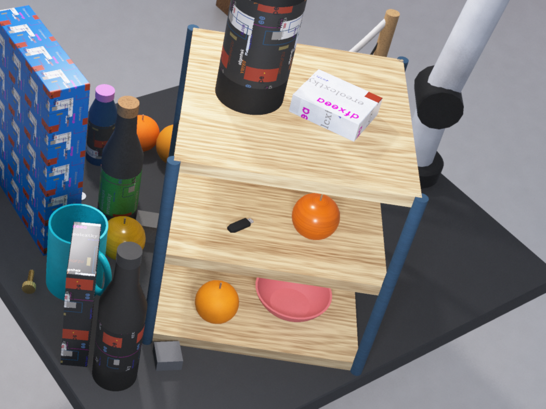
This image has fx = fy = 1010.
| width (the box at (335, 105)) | 0.1 m |
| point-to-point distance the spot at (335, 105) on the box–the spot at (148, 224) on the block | 0.4 m |
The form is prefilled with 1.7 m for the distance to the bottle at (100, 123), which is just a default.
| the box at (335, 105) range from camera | 1.2 m |
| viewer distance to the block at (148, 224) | 1.5 m |
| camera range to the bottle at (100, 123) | 1.6 m |
